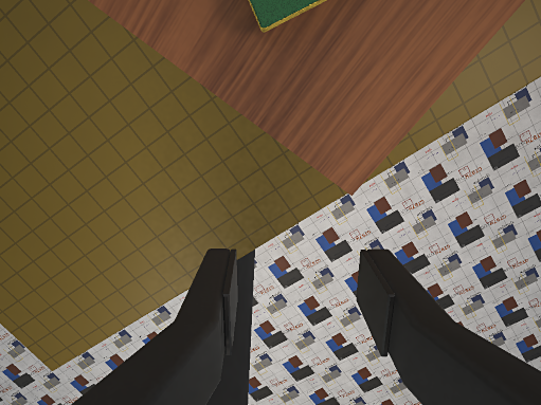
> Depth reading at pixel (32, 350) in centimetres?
40.7
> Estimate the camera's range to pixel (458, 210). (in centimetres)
112.6
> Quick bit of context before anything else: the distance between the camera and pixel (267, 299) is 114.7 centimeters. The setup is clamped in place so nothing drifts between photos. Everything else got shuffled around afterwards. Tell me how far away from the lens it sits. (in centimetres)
114.7
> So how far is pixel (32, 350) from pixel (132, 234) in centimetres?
19.8
